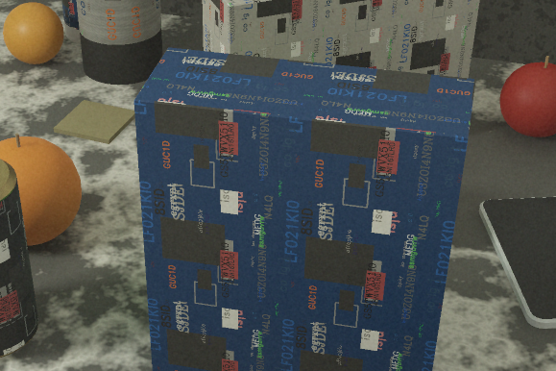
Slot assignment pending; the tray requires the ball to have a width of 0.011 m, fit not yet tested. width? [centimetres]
roughly 5.6 cm
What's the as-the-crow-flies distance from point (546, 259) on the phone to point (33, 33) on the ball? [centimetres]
roughly 50.9 cm
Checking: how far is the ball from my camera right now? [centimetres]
roughly 98.2 cm
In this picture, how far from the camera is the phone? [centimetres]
roughly 75.7 cm
